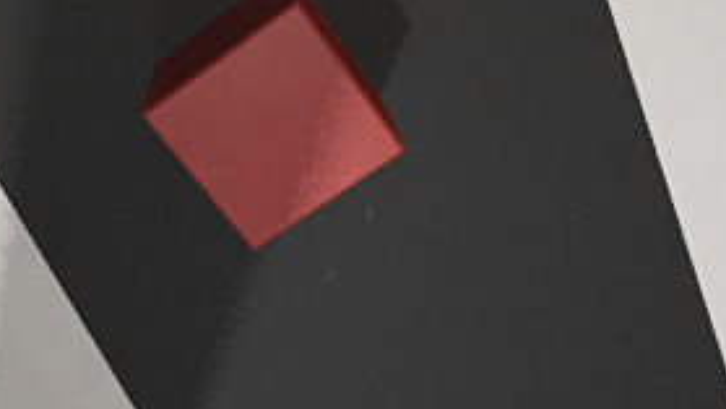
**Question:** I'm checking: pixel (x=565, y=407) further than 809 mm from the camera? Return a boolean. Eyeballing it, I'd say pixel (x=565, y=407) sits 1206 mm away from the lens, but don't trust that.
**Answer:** False.

